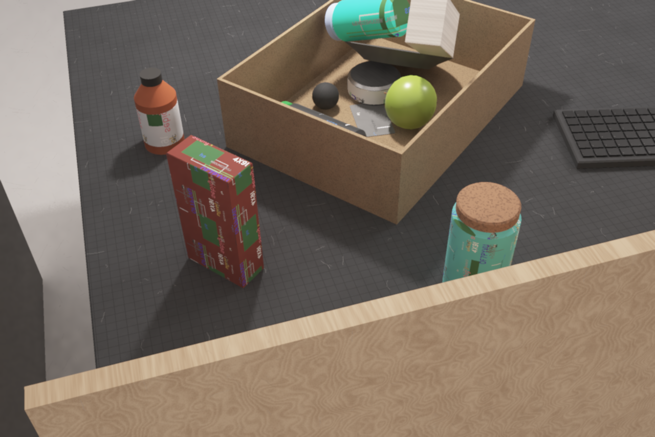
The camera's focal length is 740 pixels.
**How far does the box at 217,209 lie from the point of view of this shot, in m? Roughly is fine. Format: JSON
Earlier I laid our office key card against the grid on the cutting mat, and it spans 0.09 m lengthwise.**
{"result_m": 0.83}

